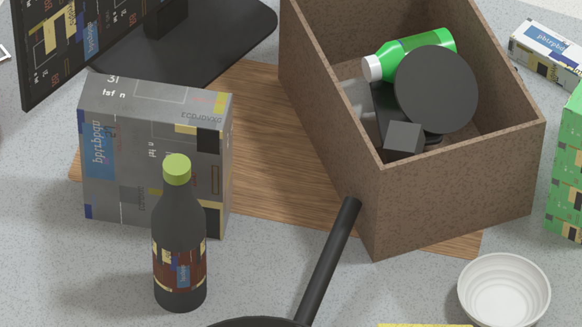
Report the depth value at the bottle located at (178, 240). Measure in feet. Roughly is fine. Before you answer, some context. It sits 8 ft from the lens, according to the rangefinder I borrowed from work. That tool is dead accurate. 8 ft
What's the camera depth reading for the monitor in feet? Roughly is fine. 9 ft
